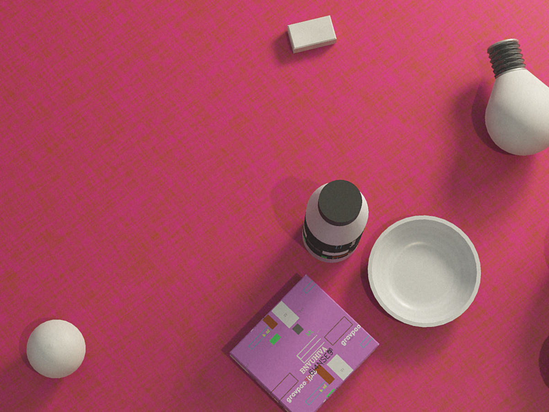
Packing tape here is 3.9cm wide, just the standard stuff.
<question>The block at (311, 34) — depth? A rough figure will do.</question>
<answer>106cm.</answer>
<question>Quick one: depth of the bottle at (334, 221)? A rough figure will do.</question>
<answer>93cm.</answer>
